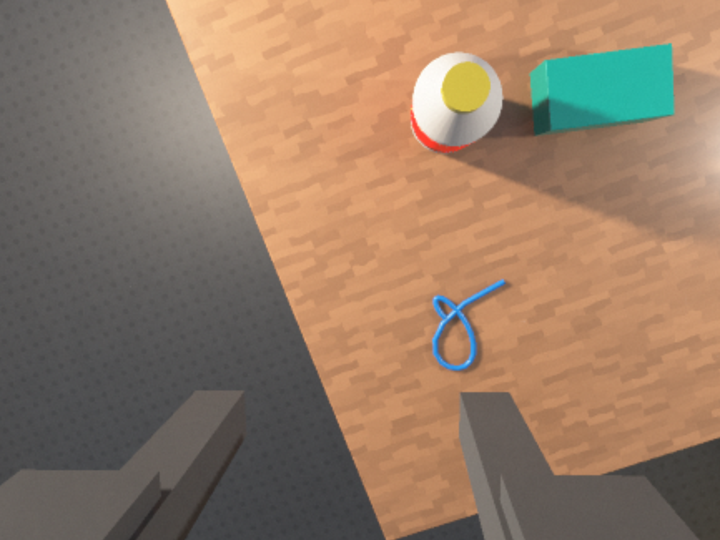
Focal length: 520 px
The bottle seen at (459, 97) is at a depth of 0.321 metres.
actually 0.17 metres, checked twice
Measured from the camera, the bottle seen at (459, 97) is 0.17 metres away.
